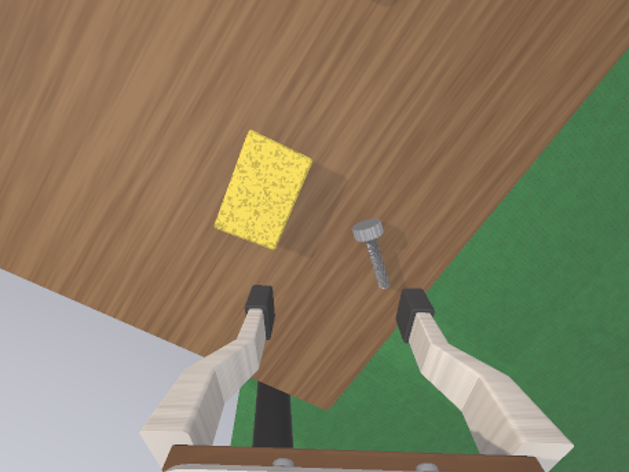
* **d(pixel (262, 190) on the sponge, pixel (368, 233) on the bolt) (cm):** 10.5
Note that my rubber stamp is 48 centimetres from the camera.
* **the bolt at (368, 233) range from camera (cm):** 23.8
